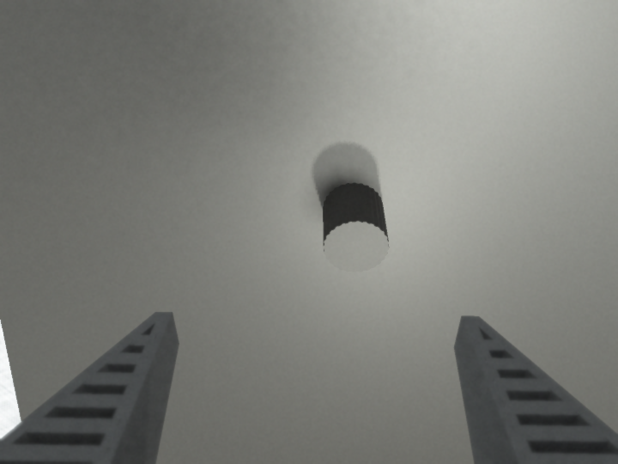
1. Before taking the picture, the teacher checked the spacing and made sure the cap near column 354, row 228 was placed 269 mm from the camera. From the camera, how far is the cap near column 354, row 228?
269 mm
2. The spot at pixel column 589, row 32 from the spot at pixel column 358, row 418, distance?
305 mm
